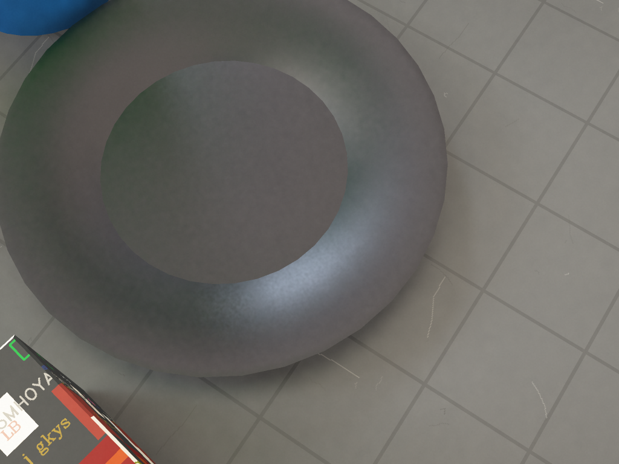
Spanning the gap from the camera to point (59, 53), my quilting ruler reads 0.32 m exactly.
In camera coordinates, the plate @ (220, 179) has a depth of 0.311 m.
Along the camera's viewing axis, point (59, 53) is 0.32 m out.
